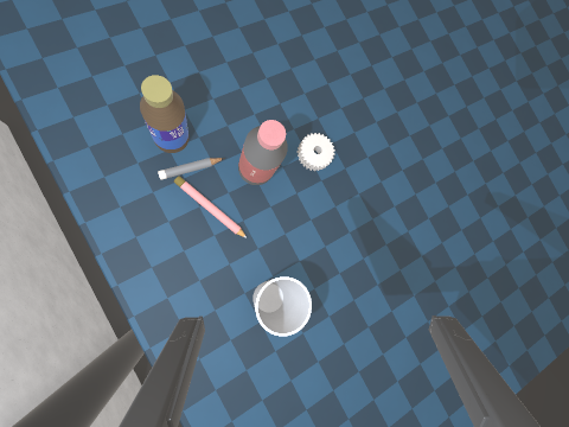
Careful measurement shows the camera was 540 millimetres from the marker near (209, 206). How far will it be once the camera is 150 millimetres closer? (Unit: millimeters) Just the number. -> 390
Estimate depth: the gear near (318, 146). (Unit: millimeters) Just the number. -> 589
